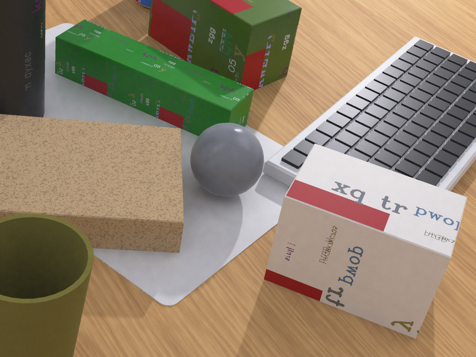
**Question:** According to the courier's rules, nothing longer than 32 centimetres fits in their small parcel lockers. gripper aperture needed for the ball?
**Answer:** ~5.5 centimetres

